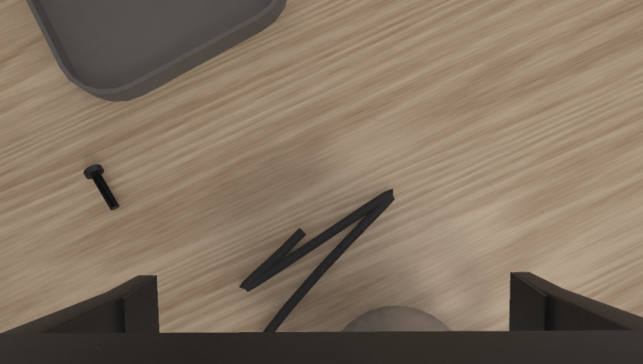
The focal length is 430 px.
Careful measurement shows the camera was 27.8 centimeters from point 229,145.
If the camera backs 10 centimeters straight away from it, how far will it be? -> 37.8 centimeters
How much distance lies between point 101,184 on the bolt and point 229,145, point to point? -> 8.3 centimeters
